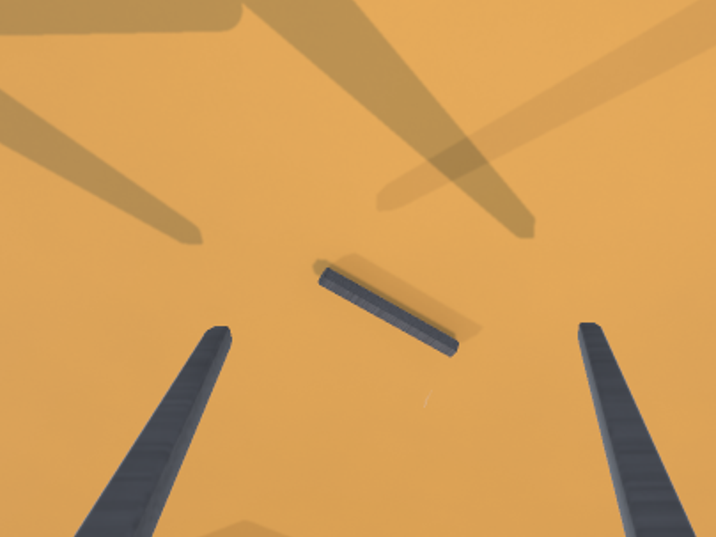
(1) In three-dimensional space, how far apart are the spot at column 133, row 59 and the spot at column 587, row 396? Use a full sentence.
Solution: The distance from the spot at column 133, row 59 to the spot at column 587, row 396 is 123 millimetres.
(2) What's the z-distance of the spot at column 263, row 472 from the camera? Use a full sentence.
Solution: The depth of the spot at column 263, row 472 is 181 millimetres.
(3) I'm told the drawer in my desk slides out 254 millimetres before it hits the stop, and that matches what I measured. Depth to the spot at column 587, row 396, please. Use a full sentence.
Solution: The camera is separated from the spot at column 587, row 396 by 154 millimetres.
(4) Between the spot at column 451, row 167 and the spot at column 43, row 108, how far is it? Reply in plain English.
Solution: Straight-line distance, the spot at column 43, row 108 to the spot at column 451, row 167: 77 millimetres.
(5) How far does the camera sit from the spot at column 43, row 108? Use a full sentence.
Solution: The range from the camera to the spot at column 43, row 108 is 129 millimetres.
